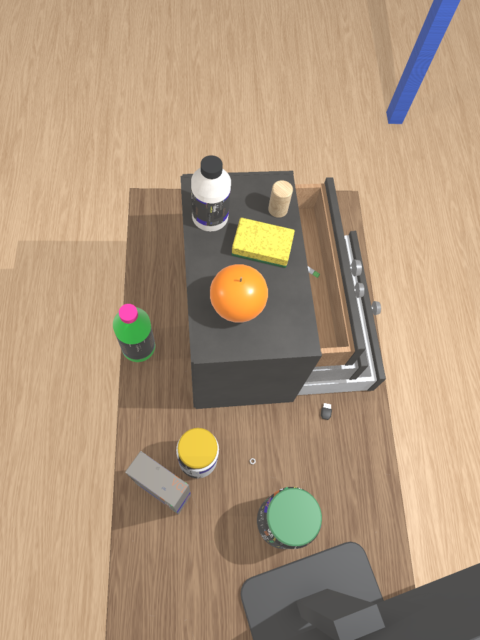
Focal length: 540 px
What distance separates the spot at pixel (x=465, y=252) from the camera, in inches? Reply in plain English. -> The camera is separated from the spot at pixel (x=465, y=252) by 77 inches.
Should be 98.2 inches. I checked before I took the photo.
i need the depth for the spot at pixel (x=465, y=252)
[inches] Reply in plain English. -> The camera is separated from the spot at pixel (x=465, y=252) by 98.2 inches.
